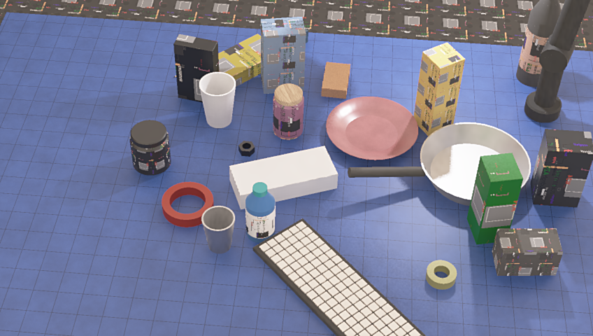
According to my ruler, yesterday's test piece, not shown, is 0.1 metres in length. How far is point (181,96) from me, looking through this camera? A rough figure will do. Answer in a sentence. The z-distance from the camera to point (181,96) is 2.4 metres.
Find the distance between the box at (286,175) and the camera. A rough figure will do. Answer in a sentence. The range from the camera to the box at (286,175) is 2.1 metres.
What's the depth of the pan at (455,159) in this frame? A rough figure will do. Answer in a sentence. The distance between the lens and the pan at (455,159) is 2.2 metres.
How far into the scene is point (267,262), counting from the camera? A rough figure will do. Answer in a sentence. Seen from the camera, point (267,262) lies at a depth of 2 metres.
